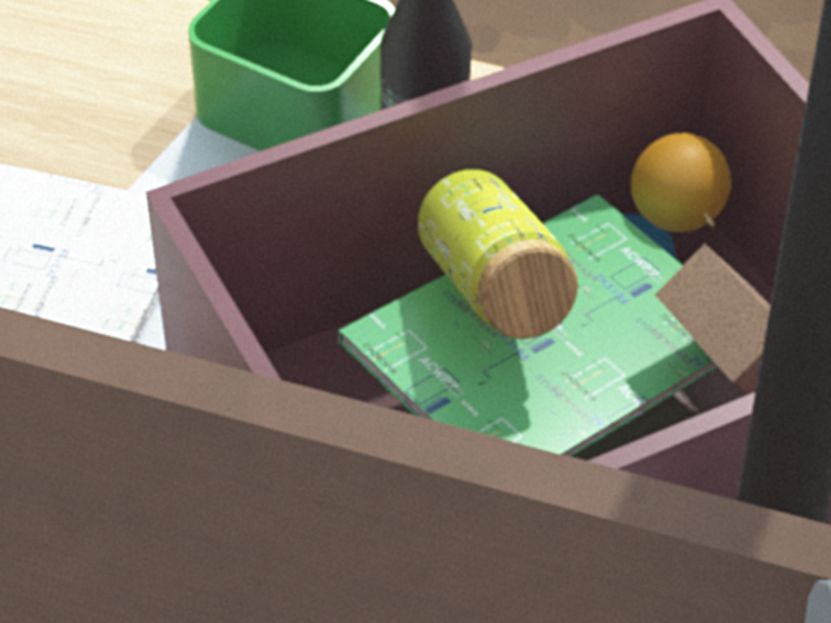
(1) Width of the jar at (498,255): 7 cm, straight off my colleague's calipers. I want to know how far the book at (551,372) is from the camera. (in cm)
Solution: 149 cm.
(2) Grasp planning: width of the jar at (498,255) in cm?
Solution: 7 cm.
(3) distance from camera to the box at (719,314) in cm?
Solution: 144 cm.
